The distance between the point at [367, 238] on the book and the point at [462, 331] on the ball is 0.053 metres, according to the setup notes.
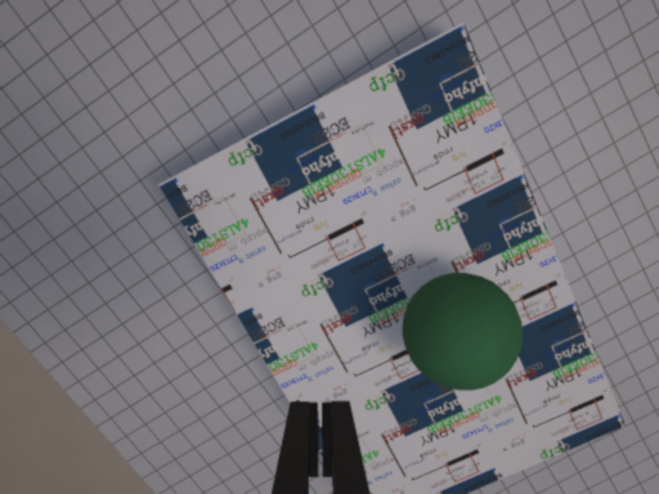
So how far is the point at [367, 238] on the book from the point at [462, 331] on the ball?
That's given as 0.053 metres.
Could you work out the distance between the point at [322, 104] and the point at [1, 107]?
I get 0.131 metres.
